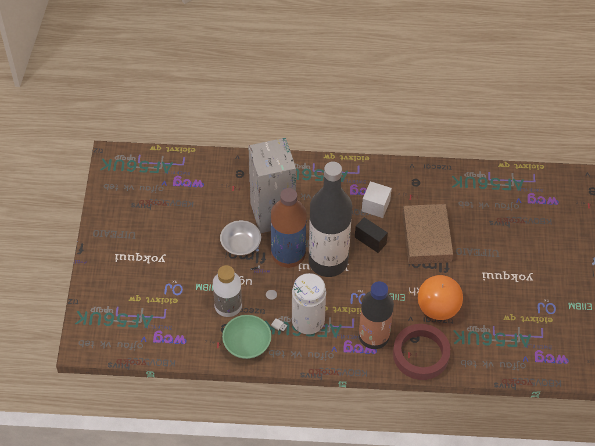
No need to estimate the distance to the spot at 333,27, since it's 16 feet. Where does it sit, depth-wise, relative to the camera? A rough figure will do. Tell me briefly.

The depth is 16 feet.

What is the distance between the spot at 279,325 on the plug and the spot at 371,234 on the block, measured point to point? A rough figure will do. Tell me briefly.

Straight line: 1 foot.

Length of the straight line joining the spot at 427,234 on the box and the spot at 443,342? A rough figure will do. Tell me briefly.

1 foot

